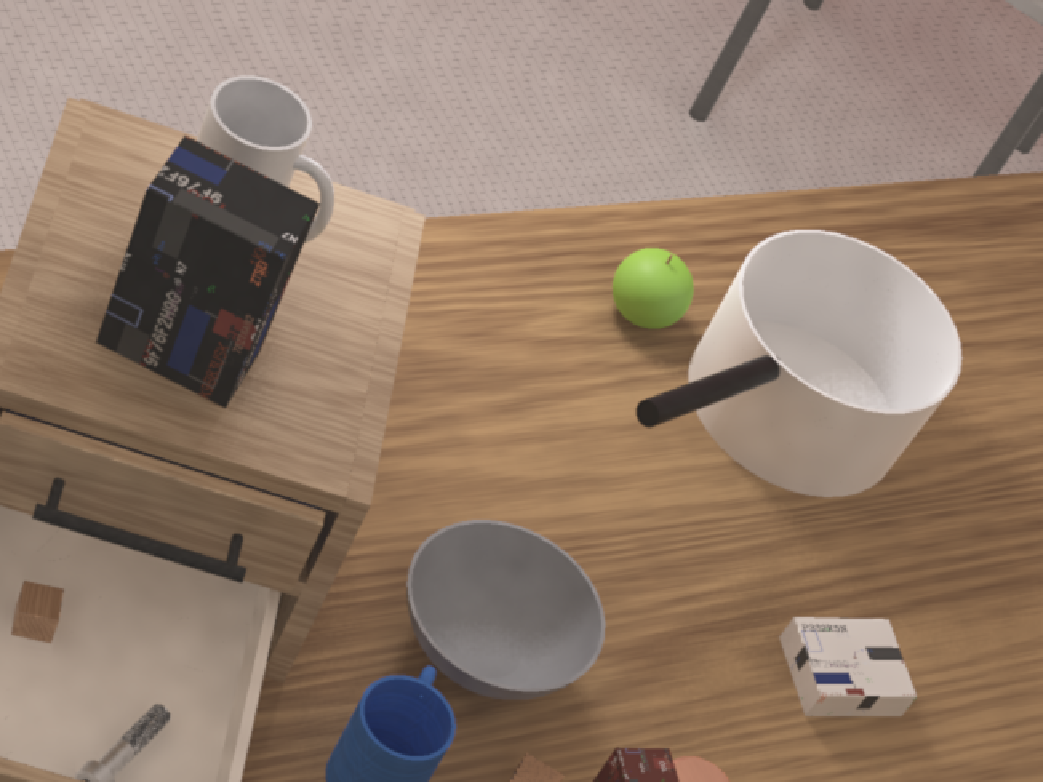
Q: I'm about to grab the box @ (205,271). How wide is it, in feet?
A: Approx. 0.3ft.
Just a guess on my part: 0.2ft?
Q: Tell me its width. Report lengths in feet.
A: Approx. 0.3ft.
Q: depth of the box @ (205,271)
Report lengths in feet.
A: Approx. 5.3ft.
